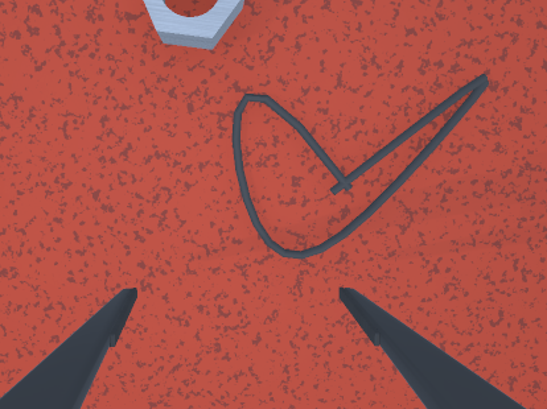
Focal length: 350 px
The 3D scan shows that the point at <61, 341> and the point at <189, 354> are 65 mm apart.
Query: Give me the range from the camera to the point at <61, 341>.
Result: About 171 mm.
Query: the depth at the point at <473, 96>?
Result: About 177 mm.
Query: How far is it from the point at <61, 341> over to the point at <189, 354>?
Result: 65 mm.
